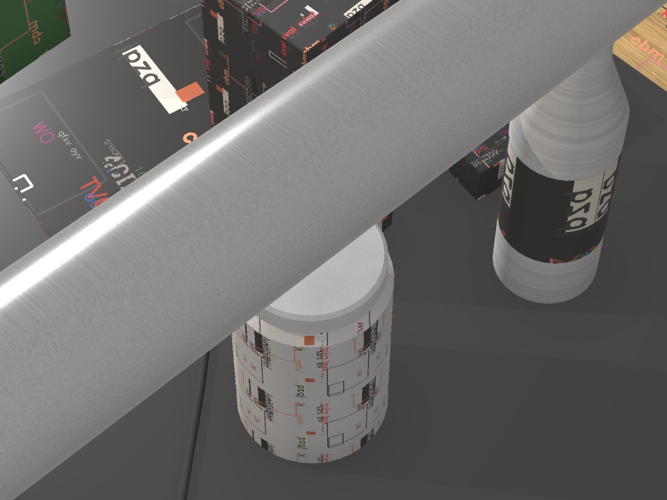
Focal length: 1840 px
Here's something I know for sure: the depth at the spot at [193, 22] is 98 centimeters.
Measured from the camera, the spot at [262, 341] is 76 centimeters away.
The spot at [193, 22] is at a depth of 98 centimeters.
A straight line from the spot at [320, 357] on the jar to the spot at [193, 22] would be 29 centimeters long.
